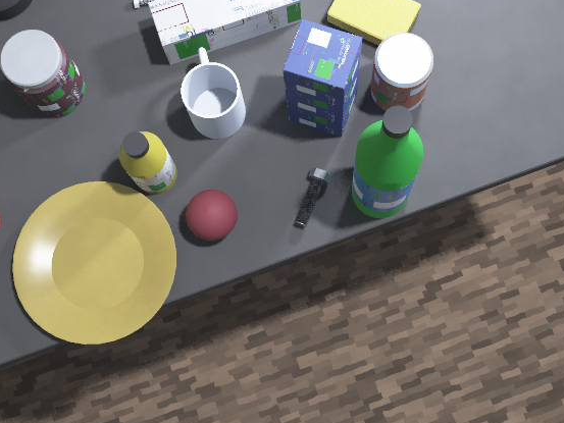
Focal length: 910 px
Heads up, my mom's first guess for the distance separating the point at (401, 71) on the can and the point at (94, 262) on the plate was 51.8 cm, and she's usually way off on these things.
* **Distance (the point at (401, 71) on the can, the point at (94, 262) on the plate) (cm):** 47
